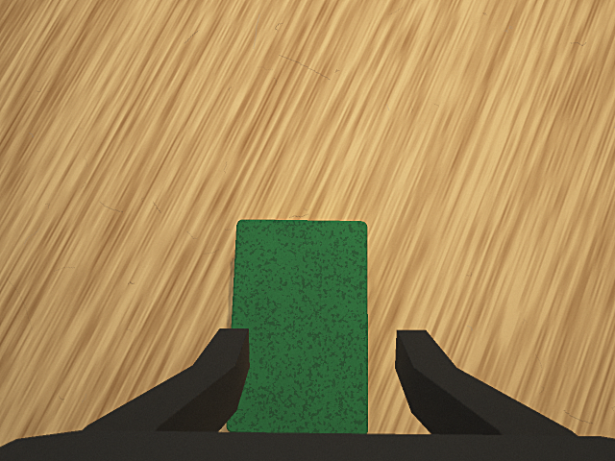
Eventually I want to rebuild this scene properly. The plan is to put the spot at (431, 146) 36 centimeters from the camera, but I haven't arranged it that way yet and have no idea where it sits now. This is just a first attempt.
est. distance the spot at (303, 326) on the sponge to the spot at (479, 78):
19.3 centimeters
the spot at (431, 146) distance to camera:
27.1 centimeters
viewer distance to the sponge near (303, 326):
22.2 centimeters
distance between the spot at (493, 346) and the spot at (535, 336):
2.5 centimeters
